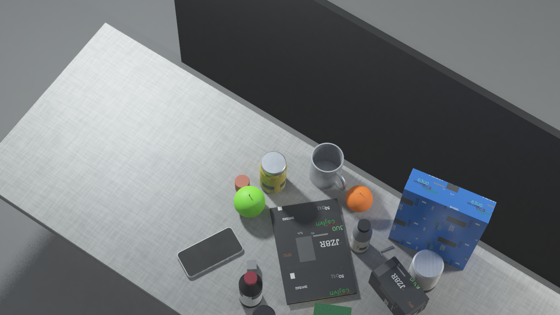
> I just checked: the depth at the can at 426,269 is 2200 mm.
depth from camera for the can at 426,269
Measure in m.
2.2 m.
